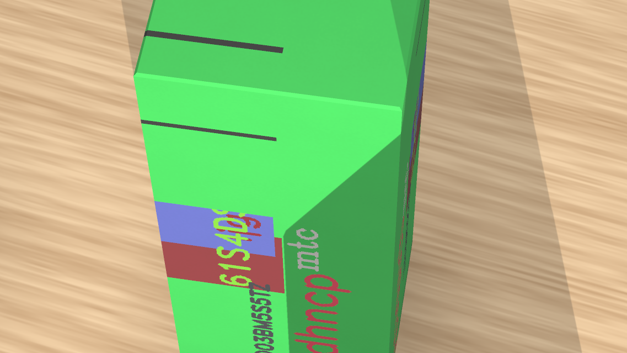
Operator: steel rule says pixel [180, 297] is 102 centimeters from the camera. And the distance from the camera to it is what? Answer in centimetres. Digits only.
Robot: 102
